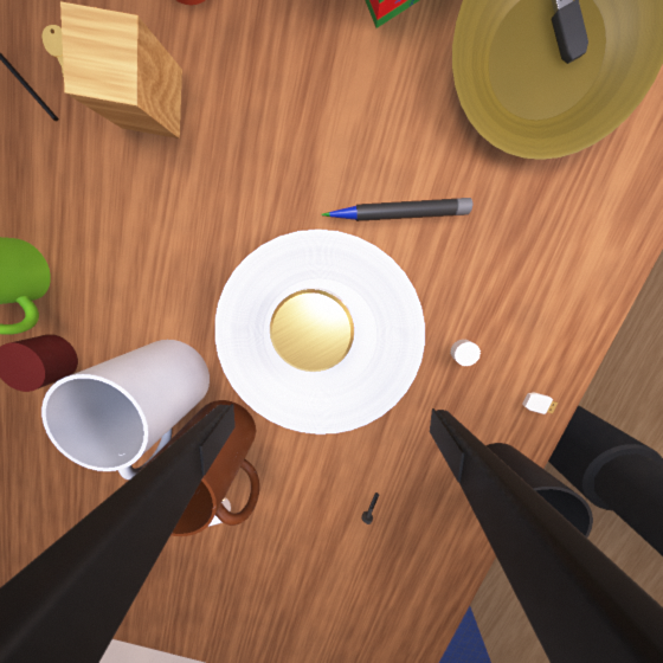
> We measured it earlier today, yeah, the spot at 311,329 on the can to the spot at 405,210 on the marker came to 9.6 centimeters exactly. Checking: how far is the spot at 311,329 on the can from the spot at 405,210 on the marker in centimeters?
9.6 centimeters
